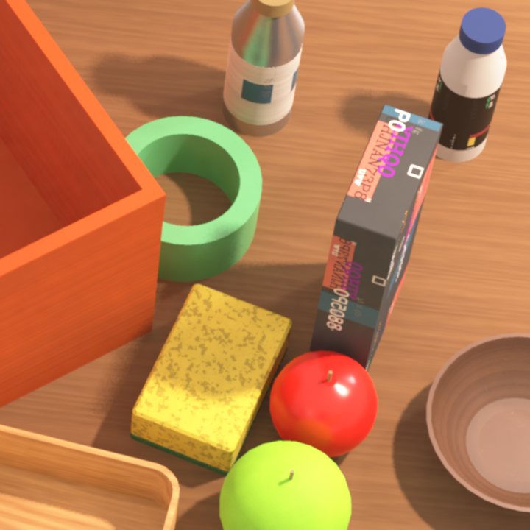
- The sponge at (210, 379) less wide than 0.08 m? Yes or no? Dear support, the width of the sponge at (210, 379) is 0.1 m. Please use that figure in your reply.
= no
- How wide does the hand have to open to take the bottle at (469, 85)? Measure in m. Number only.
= 0.06
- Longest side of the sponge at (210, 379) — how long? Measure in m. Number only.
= 0.15
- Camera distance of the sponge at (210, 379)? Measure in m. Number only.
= 2.41
